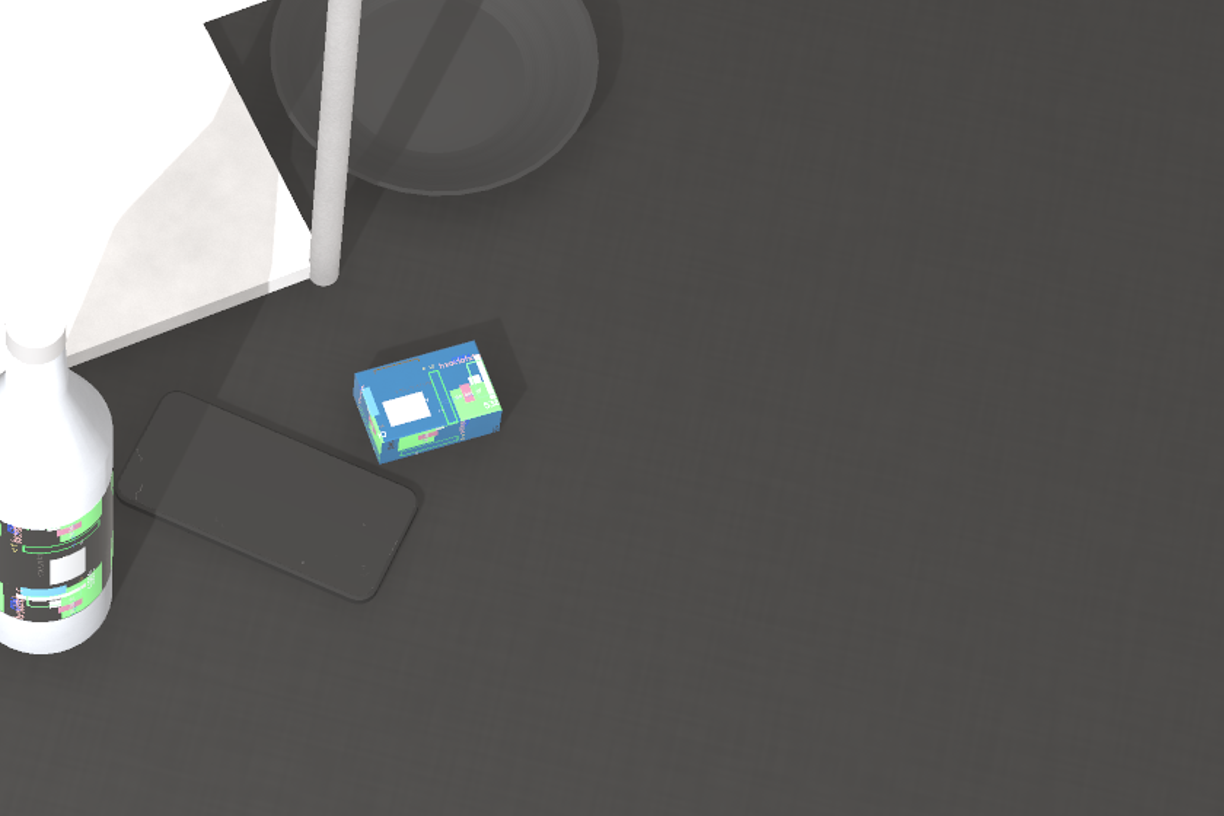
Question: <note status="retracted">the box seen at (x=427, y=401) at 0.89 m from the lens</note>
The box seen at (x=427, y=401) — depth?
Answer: around 2.68 m

